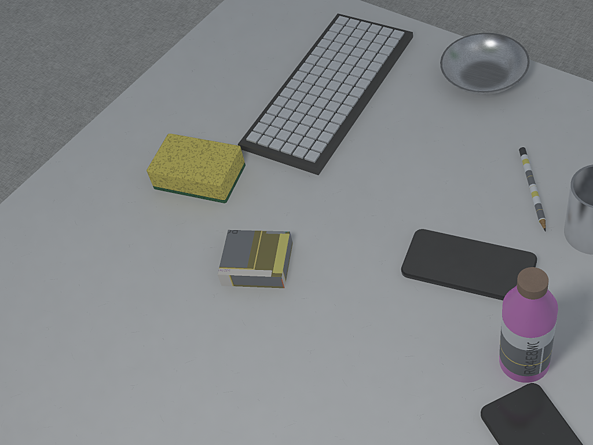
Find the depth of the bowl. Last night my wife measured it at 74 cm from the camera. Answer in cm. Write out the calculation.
Distance from the camera = 74.0 cm (your figure)
So the depth is 74.0 cm.
